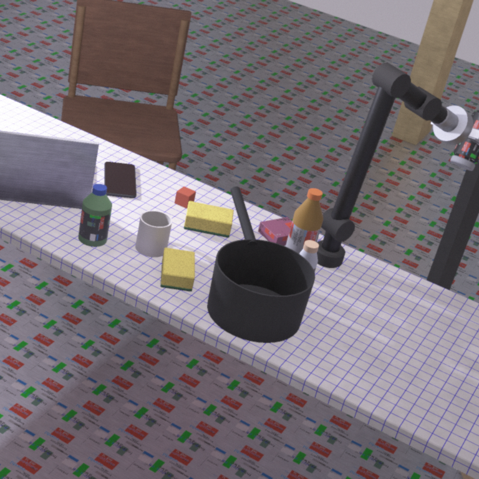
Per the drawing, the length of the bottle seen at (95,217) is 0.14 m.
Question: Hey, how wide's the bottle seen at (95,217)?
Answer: 0.06 m

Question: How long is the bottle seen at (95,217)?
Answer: I'll go with the given 0.14 m.

